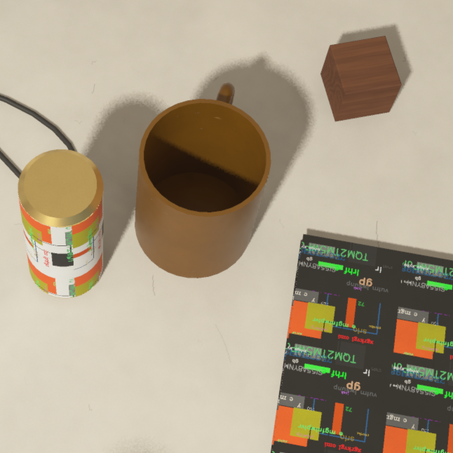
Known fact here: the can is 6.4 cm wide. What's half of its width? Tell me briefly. It works out to 3.2 cm.
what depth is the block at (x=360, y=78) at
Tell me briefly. That's 109.9 cm.
